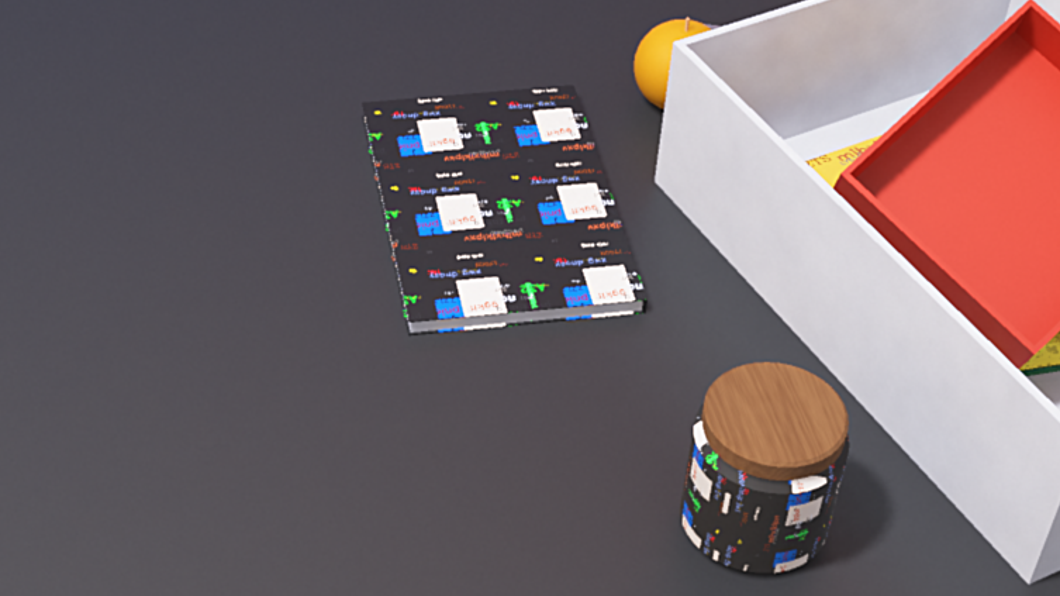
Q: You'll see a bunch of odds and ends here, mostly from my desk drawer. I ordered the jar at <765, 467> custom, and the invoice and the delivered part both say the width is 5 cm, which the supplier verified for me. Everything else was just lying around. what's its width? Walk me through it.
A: True size ≈ 5.0 cm (as stated)
There's nothing to calculate: the width is 5.0 cm.
